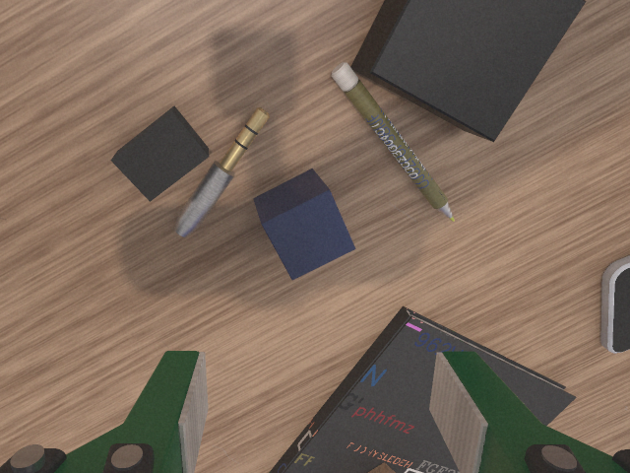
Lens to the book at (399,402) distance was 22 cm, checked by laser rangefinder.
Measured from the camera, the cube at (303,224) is 15 cm away.
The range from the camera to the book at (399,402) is 22 cm.
